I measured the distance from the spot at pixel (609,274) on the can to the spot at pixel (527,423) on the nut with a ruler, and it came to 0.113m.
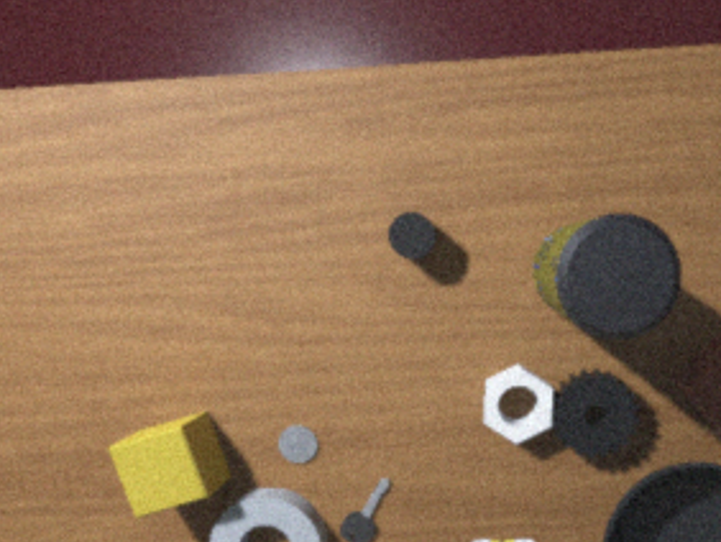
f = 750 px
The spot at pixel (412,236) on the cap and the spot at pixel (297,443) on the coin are 0.109m apart.
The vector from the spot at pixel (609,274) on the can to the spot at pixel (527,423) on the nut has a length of 0.113m.
